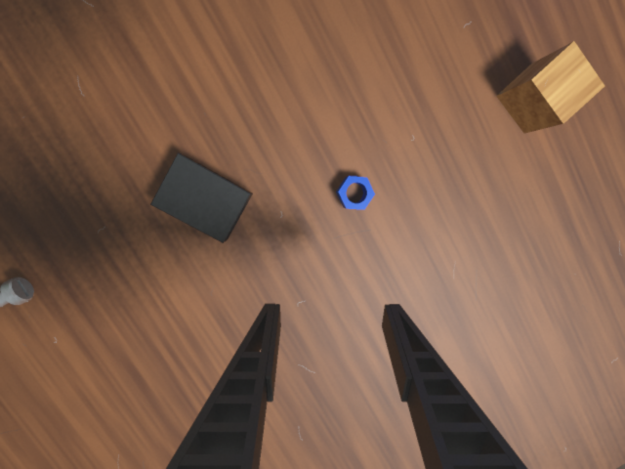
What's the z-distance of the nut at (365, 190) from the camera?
202 millimeters.
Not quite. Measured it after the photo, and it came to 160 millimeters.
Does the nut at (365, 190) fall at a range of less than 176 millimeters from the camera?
Yes.
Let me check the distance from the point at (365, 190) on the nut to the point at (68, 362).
166 millimeters.
